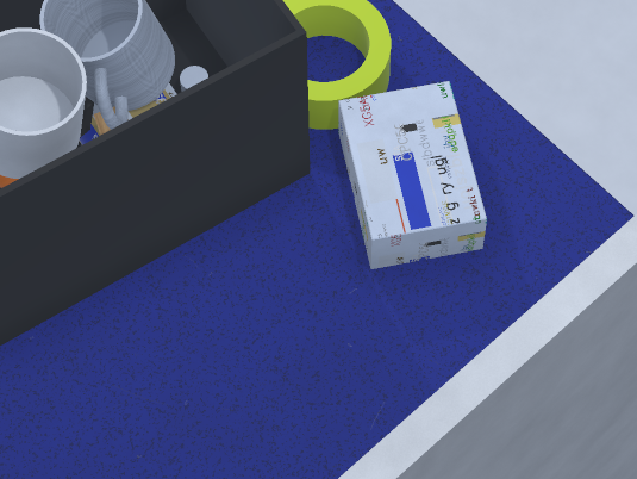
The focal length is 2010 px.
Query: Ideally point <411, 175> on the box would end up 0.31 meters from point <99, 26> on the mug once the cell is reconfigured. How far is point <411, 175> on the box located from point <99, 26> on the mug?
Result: Taking depth into account, point <411, 175> on the box and point <99, 26> on the mug are 0.28 meters apart.
